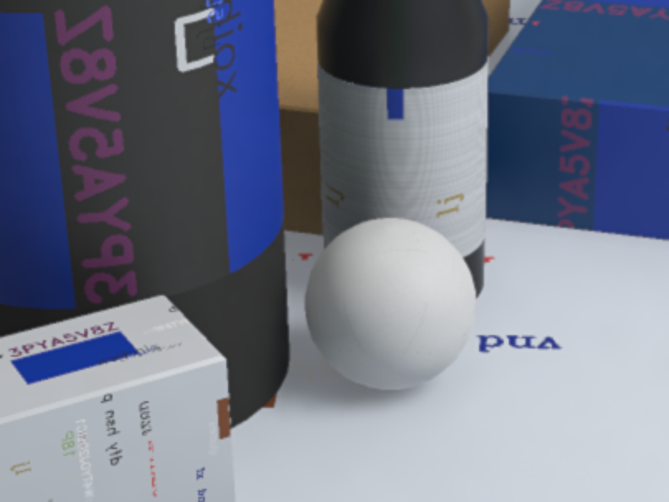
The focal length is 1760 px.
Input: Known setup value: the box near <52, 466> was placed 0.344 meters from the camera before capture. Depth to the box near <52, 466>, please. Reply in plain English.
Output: You said it's 0.344 meters.
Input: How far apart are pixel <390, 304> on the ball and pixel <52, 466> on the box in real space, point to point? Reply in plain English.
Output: It comes to 0.097 meters.
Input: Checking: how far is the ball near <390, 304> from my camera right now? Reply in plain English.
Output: That's 0.407 meters.
